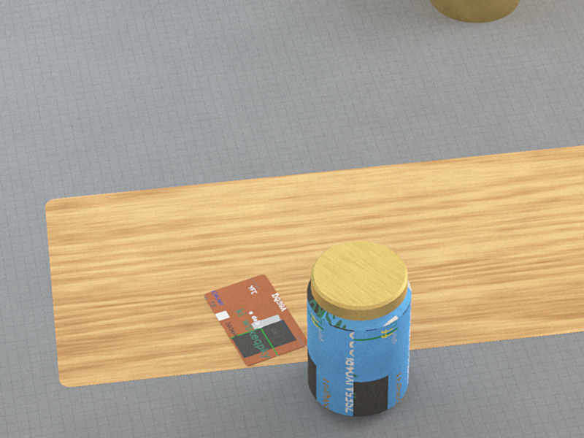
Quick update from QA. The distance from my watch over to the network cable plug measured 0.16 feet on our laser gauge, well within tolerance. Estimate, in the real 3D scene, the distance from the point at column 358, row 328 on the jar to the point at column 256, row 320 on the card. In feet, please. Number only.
0.5
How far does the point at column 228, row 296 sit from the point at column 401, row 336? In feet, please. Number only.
0.6
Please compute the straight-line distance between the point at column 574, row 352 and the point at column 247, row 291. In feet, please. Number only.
0.9
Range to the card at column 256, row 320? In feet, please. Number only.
5.8
